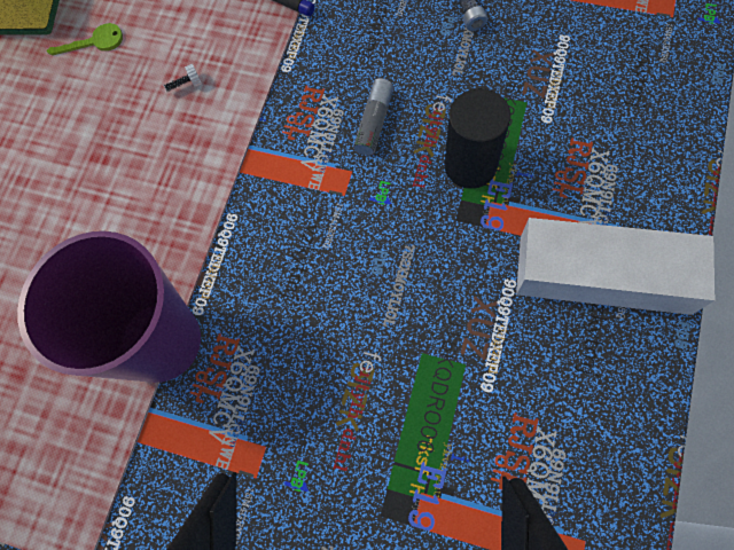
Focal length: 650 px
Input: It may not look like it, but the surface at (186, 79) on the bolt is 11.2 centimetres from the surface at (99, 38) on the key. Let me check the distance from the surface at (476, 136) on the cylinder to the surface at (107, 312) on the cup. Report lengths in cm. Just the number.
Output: 31.9
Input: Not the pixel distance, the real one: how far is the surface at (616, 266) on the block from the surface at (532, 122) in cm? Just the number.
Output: 16.4
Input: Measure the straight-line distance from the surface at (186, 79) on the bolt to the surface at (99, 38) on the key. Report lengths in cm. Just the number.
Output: 11.2
